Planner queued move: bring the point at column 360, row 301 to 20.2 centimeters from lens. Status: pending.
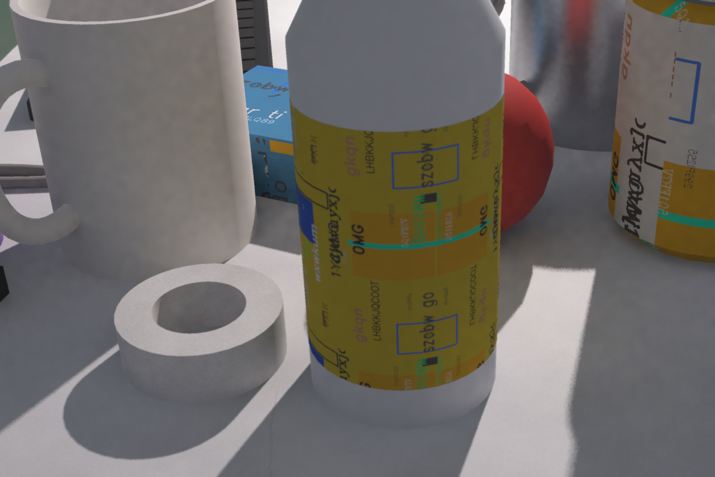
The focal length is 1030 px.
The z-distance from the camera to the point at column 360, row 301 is 29.9 centimeters.
